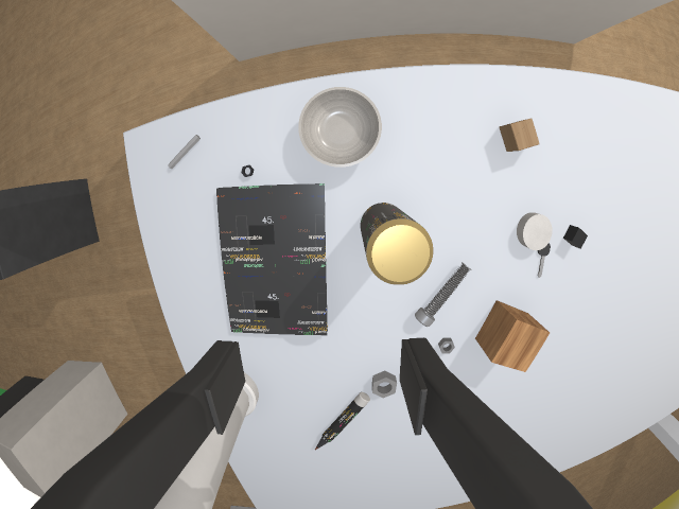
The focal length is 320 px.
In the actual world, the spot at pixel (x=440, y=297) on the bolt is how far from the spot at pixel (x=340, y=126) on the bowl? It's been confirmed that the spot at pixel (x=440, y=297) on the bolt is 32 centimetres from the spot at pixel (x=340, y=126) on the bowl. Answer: 32 centimetres
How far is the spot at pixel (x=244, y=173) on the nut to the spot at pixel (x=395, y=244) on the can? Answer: 29 centimetres
